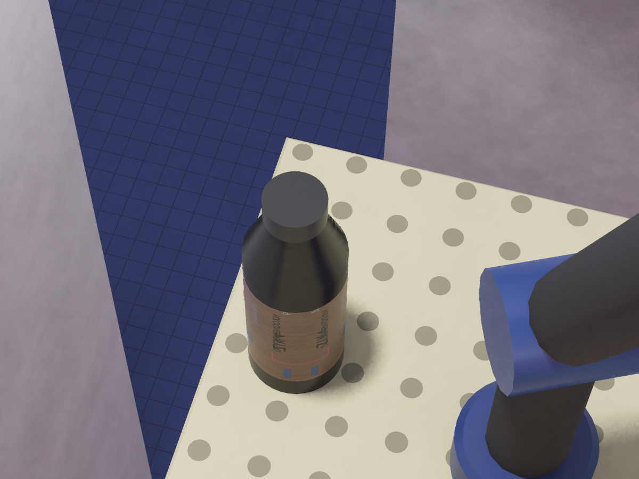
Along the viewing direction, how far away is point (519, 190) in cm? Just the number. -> 150.9
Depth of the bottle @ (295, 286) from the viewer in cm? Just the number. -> 71.4
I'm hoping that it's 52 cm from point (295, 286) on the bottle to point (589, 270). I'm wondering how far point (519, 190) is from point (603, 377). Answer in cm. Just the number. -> 87.2
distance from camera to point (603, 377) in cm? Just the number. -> 64.7
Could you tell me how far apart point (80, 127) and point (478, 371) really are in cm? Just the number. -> 127.6
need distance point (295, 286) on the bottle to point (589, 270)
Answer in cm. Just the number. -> 21.2
